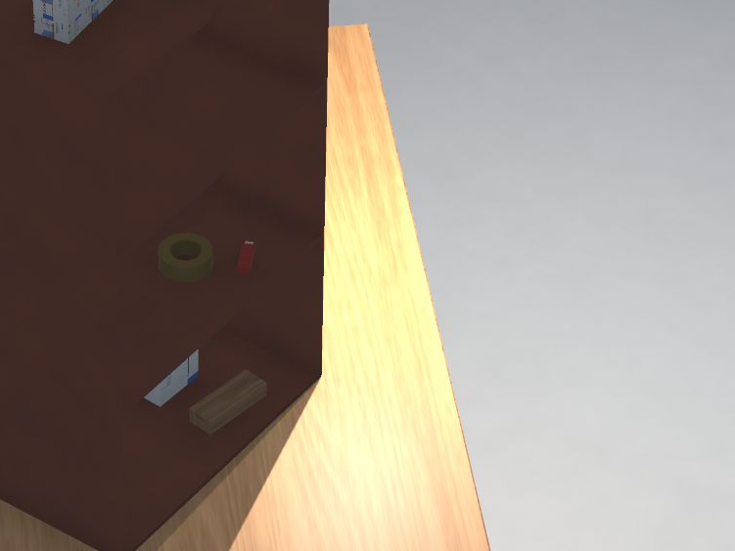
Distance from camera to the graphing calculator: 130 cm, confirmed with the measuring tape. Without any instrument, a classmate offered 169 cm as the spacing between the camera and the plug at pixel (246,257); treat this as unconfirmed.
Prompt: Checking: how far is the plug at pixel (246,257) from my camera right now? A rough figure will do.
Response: 347 cm

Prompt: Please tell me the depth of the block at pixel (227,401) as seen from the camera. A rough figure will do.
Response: 357 cm

